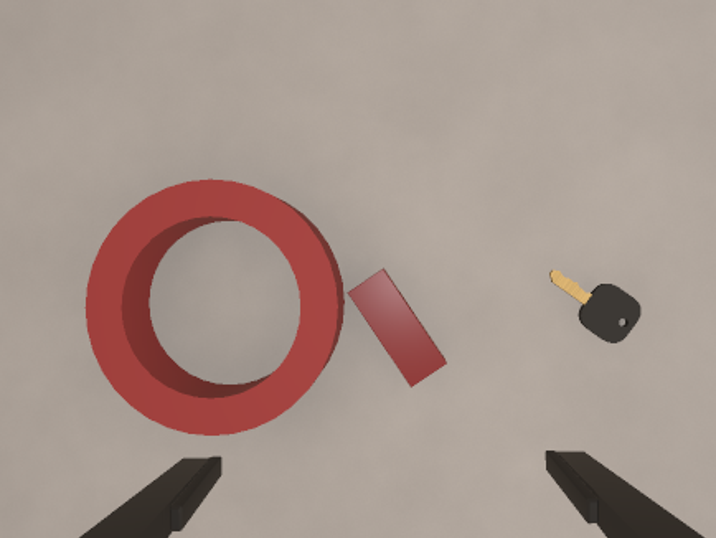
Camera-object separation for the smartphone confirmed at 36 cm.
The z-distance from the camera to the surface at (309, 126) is 24 cm.
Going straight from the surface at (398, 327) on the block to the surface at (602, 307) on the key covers 9 cm.
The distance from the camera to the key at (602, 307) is 23 cm.
